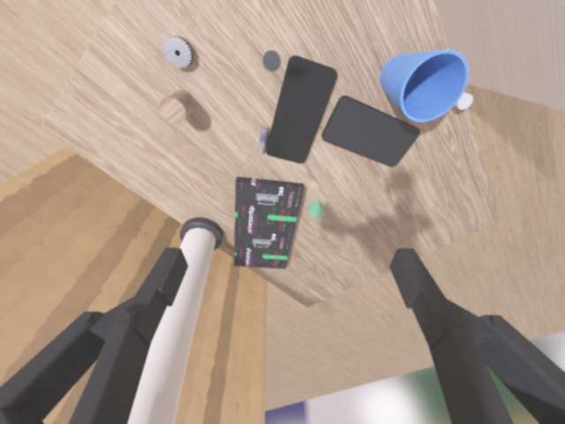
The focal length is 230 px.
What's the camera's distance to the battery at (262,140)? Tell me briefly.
Maybe 38.5cm.
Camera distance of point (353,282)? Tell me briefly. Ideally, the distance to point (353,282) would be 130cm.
65.8cm or so.
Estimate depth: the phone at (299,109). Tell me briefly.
Somewhere near 35.9cm.
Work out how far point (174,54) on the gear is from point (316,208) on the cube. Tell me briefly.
That's roughly 32.9cm.
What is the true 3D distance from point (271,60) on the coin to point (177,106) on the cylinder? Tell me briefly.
Around 14.3cm.
